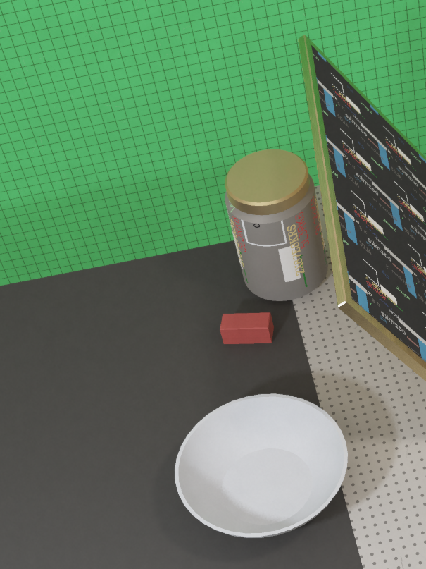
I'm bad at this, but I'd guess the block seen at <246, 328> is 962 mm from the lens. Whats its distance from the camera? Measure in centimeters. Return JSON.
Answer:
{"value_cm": 115.4}
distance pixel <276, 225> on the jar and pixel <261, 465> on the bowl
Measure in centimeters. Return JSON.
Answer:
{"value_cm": 21.1}
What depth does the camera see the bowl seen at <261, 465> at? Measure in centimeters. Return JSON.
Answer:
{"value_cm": 106.5}
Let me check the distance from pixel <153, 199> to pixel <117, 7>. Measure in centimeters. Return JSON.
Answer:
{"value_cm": 29.6}
